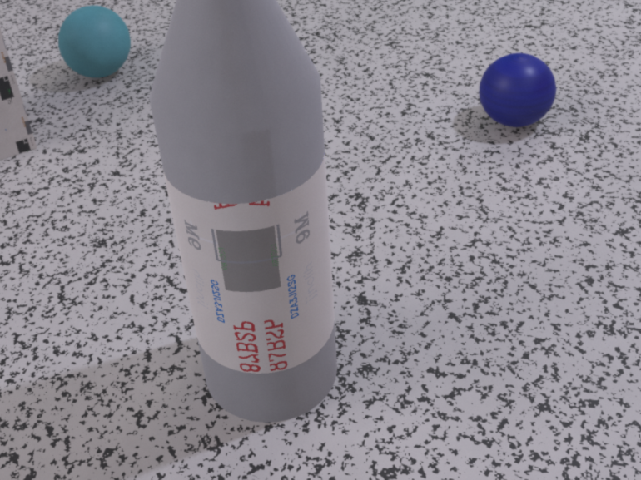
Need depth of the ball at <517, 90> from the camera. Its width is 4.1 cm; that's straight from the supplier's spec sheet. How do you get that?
Physical size = 4.1 cm (your figure)
Edges: (479, 90), (555, 90)
Apparent size = 555 - 479 = 76 px
Focal length ≈ 820 px
Distance = focal length * physical size / apparent size = 820 * 4.1 / 76 = 44.2 cm
